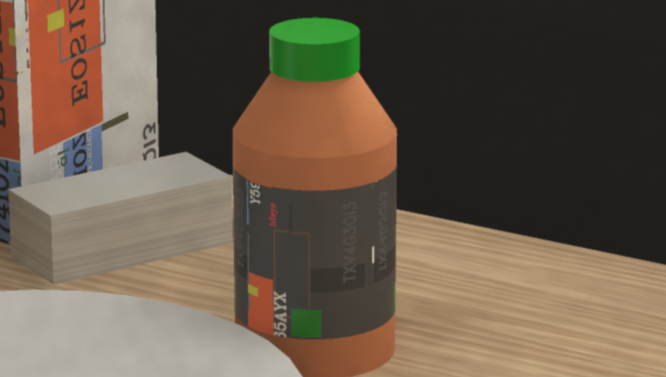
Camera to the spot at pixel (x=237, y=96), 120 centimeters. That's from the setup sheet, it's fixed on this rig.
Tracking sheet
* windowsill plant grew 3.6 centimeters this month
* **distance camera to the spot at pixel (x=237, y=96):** 120 centimeters.
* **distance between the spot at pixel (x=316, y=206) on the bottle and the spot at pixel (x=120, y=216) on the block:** 11.4 centimeters.
